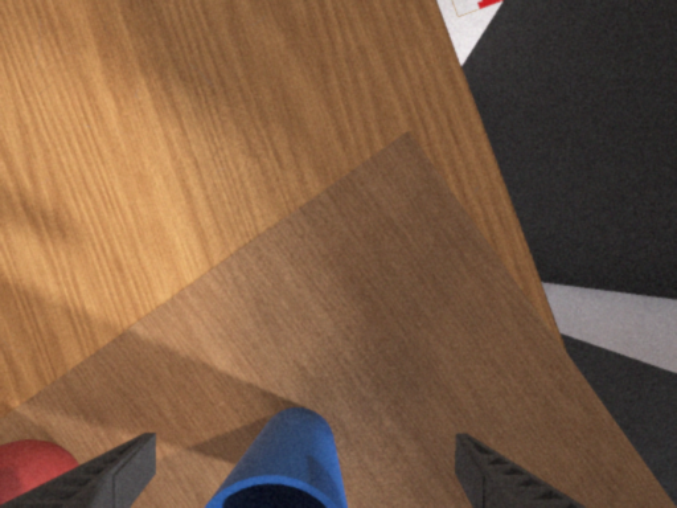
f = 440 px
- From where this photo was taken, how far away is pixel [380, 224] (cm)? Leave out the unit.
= 27.6
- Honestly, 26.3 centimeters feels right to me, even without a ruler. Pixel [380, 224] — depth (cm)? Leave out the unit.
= 27.6
